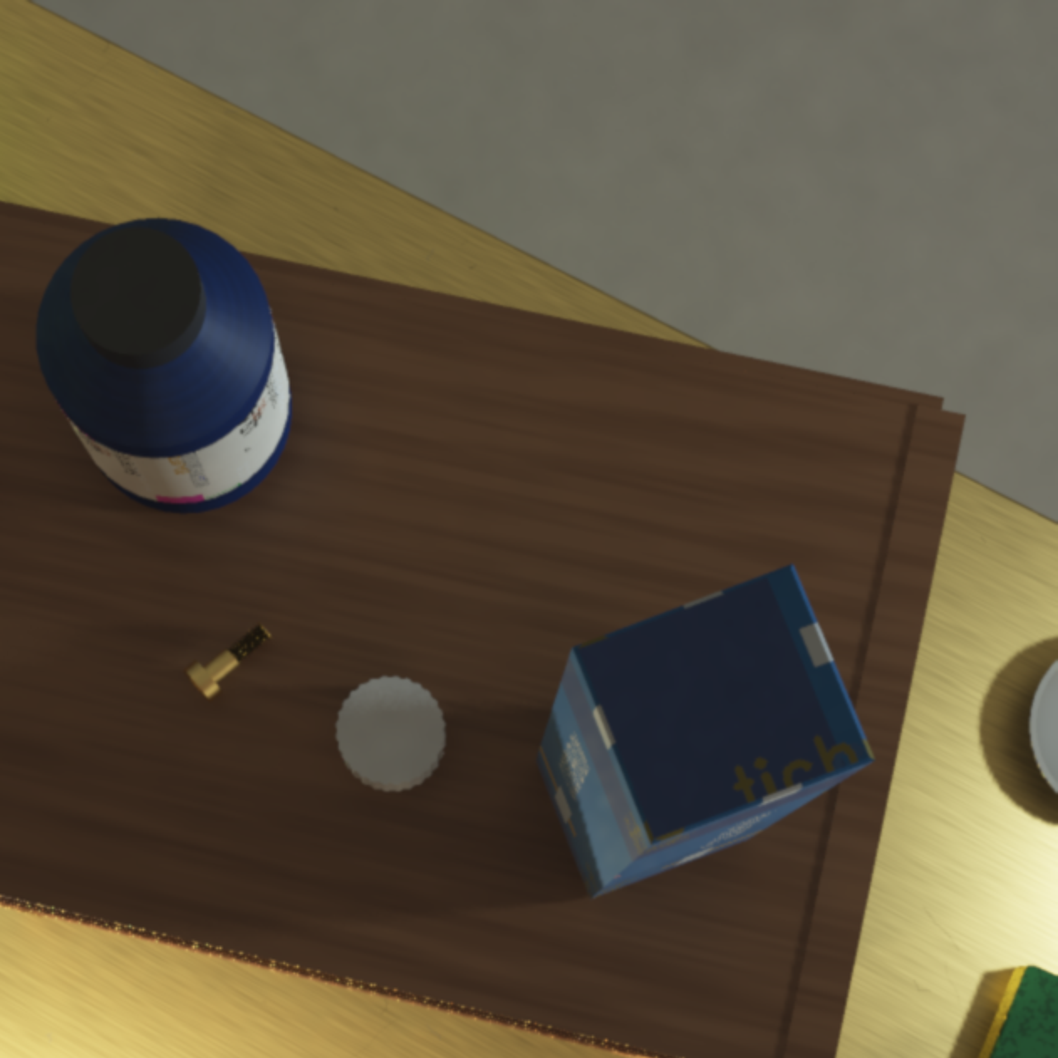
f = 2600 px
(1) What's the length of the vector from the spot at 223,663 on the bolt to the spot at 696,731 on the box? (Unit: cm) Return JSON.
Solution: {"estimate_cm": 23.1}
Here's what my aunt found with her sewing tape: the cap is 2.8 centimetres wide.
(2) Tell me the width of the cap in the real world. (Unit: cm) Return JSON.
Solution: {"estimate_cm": 2.8}
